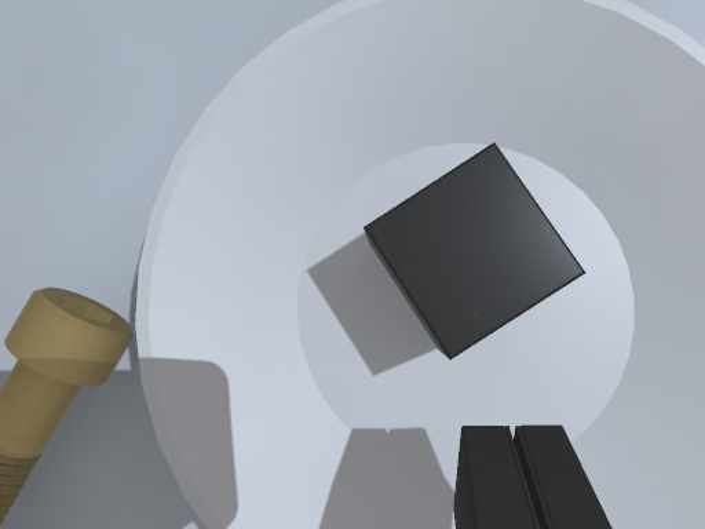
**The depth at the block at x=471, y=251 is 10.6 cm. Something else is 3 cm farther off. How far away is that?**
13.6 cm

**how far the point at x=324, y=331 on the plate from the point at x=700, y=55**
approximately 10.4 cm

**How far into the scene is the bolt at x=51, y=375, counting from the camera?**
approximately 12.2 cm

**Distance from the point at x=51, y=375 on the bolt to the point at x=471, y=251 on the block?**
approximately 9.6 cm

